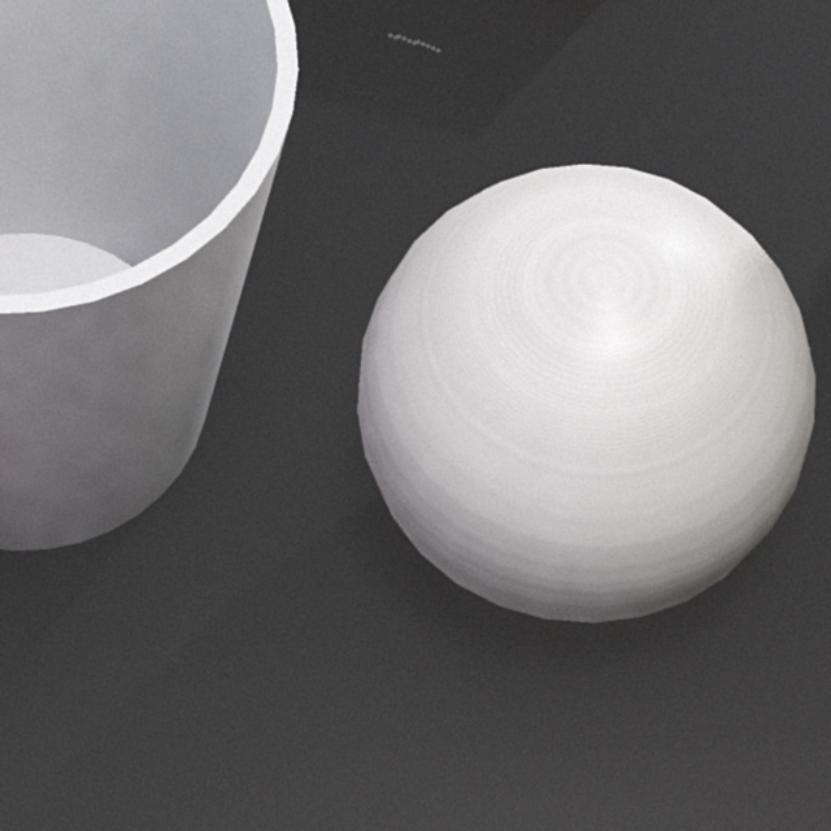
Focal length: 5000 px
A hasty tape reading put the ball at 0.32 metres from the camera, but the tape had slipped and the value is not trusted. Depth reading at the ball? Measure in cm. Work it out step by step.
Real size ≈ 7.3 cm
Edge pixels: (359, 376), (813, 410)
Size in the image = √((813 - 359)² + (410 - 376)²) = 455 px
Depth = focal length · real size / size in the image = 5000 · 7.3 / 455 = 80.2 cm
